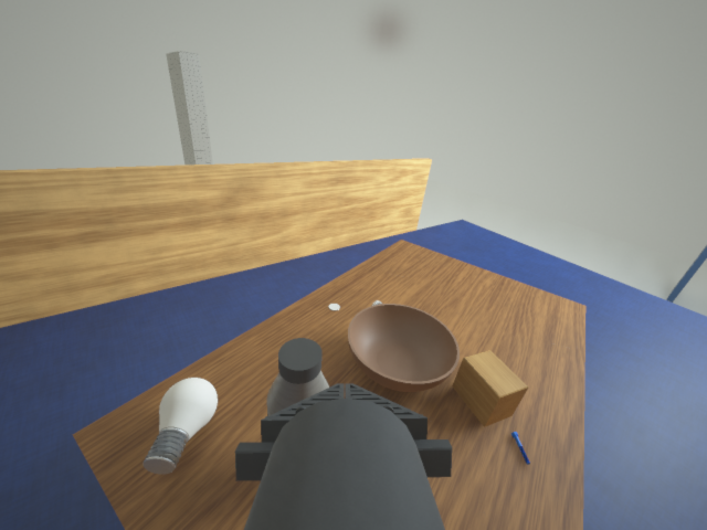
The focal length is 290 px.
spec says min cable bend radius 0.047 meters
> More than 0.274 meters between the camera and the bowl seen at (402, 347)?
yes
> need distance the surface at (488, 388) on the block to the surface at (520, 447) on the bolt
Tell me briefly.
Looks like 0.067 meters.
